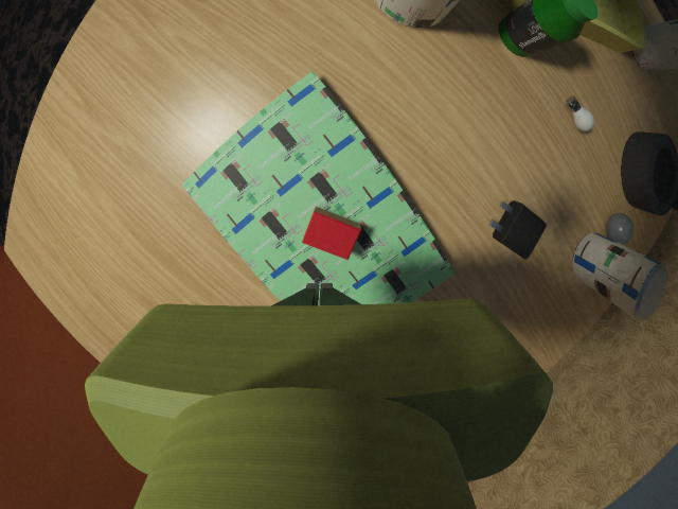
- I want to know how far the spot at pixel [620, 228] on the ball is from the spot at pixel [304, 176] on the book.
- 0.378 meters
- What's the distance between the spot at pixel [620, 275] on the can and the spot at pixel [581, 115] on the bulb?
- 0.176 meters
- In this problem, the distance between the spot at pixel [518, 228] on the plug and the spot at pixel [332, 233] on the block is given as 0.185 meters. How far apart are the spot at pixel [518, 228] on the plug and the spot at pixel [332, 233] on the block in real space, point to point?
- 0.185 meters
